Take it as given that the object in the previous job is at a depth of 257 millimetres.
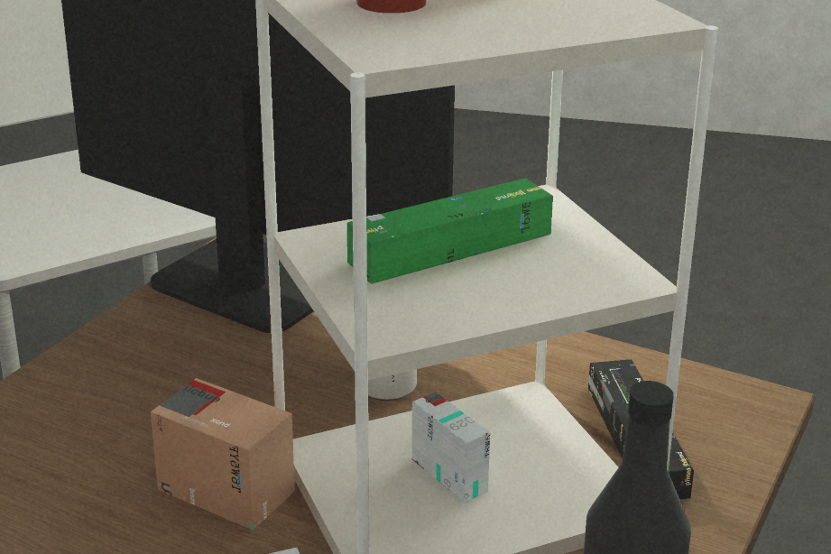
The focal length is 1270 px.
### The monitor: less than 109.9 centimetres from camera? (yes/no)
no

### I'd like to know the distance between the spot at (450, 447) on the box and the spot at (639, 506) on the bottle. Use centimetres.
33.3 centimetres

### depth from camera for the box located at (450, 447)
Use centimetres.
120.2 centimetres

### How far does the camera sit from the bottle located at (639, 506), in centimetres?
89.5 centimetres

